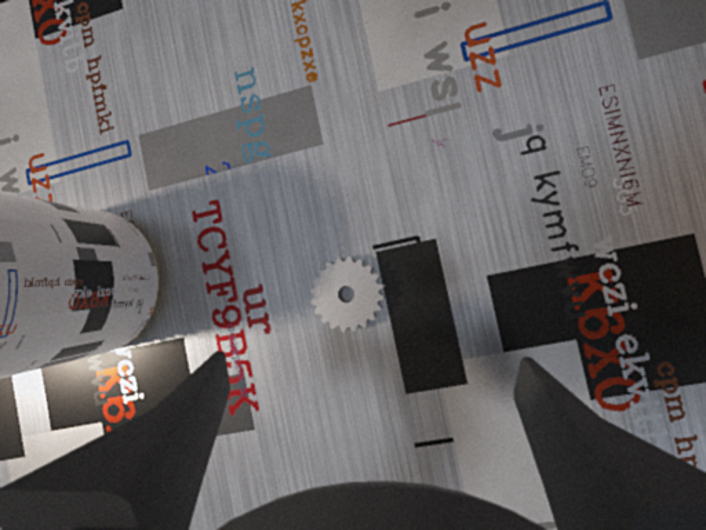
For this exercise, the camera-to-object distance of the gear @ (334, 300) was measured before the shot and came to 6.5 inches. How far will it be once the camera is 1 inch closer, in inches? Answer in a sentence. That would be 5.5 inches.
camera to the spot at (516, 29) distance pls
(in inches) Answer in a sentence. The camera is 6.4 inches from the spot at (516, 29).
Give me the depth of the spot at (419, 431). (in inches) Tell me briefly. 6.5 inches from the camera.
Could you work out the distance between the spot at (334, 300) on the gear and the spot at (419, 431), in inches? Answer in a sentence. I get 2.3 inches.
